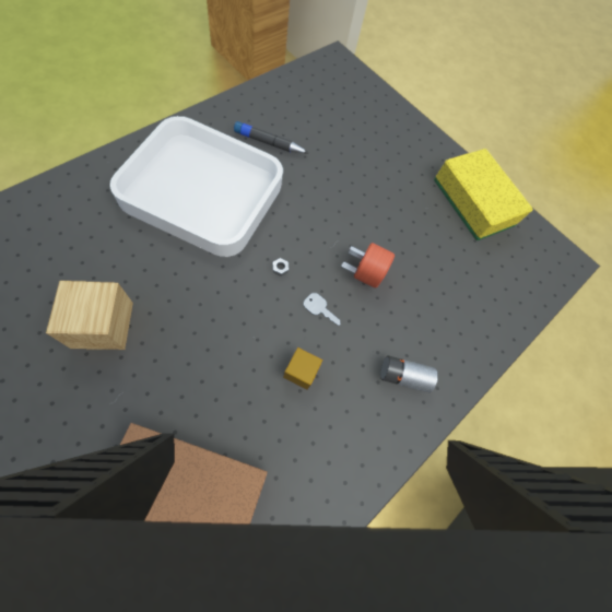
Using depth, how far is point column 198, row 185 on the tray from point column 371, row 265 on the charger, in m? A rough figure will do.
About 0.23 meters
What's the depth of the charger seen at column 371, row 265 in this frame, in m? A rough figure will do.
About 0.39 meters
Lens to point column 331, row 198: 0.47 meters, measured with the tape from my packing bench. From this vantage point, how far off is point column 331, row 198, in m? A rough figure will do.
0.47 meters
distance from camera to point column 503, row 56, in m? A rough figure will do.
About 1.76 meters
